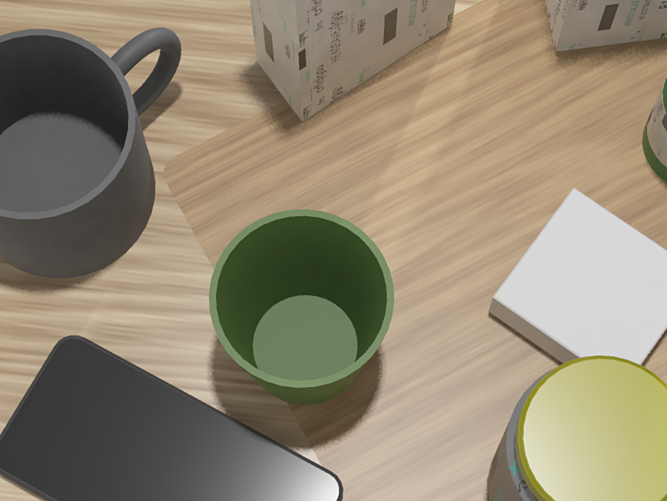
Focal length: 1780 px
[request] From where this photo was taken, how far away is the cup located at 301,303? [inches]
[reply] 32.6 in.
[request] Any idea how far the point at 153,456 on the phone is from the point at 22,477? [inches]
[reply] 2.3 in.
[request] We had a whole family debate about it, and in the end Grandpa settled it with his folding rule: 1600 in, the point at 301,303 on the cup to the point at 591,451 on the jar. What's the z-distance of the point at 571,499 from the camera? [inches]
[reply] 27 in.
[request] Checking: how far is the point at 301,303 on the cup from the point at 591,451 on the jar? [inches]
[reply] I think there's been a mix-up: it looks like 7.4 in, not 1600 in.
